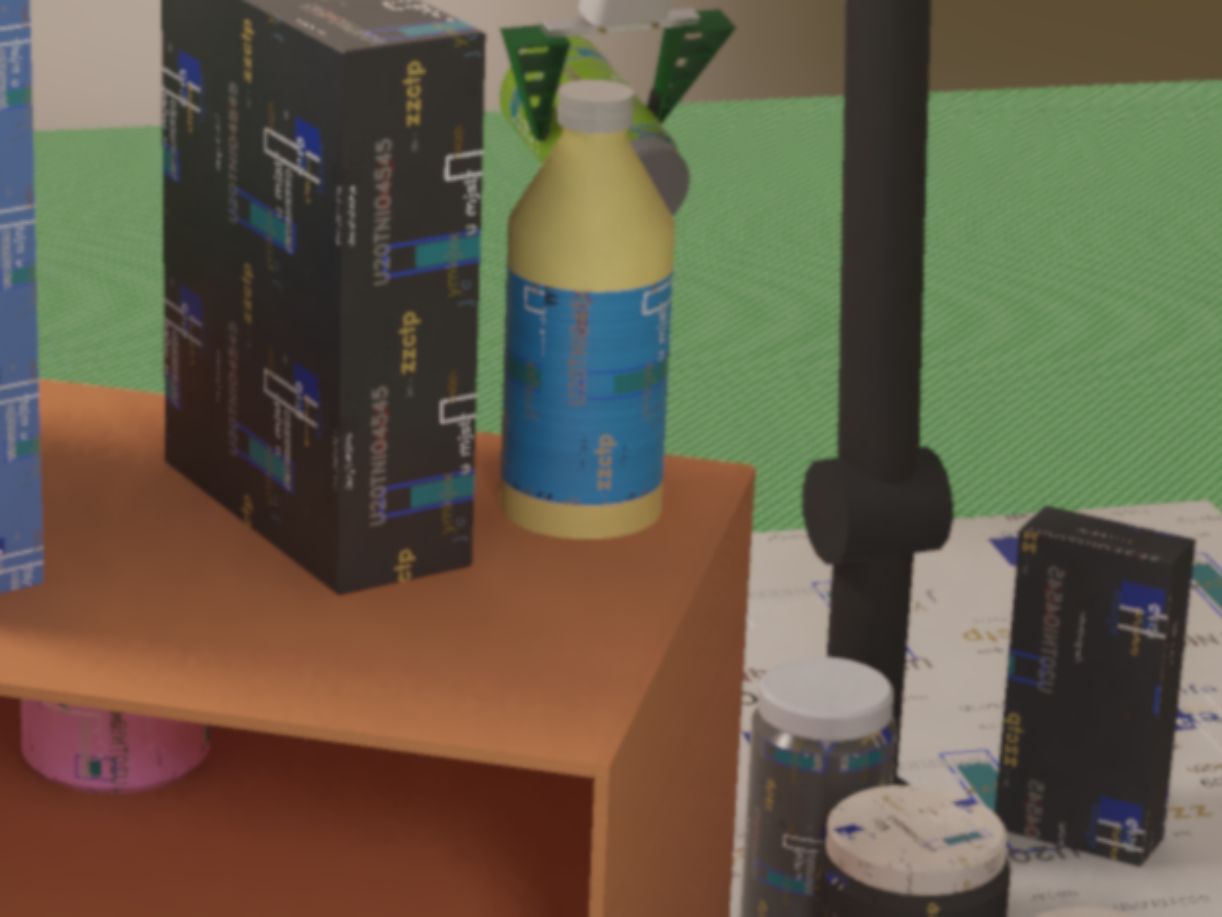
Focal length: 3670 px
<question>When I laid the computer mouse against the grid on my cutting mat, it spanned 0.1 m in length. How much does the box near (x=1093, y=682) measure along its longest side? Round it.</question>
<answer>0.2 m.</answer>
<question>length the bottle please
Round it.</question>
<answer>0.2 m.</answer>
